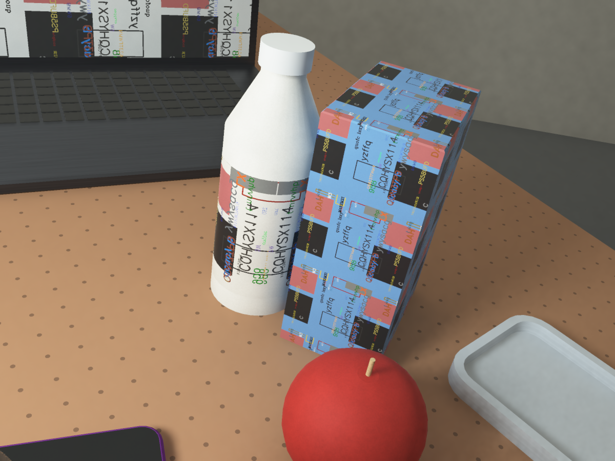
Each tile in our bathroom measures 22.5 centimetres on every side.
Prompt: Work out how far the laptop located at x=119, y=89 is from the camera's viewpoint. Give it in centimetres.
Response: 63.6

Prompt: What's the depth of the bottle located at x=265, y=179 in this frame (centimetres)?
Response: 35.5

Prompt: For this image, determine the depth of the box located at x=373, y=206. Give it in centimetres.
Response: 32.6

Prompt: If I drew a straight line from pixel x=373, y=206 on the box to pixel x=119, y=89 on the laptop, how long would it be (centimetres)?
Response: 40.5

